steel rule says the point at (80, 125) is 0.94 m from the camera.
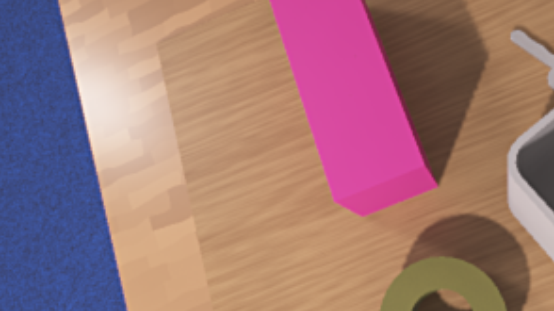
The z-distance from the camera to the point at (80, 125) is 0.94 m.
